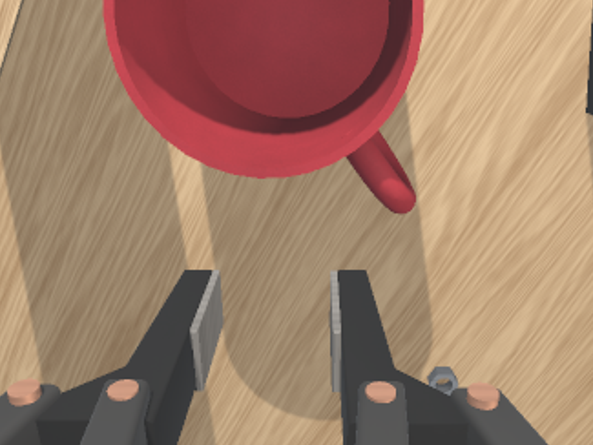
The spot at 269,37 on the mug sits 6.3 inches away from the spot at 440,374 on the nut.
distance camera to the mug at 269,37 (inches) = 8.4
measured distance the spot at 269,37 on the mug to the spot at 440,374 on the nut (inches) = 6.3
